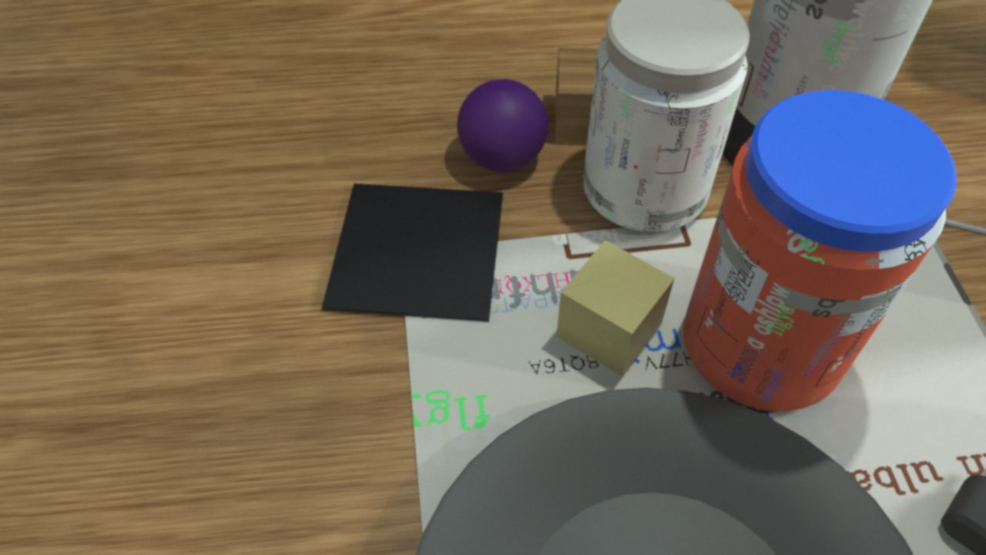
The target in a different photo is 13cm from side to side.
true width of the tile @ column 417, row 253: 9cm
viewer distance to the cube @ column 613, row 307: 41cm
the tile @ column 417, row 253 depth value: 48cm
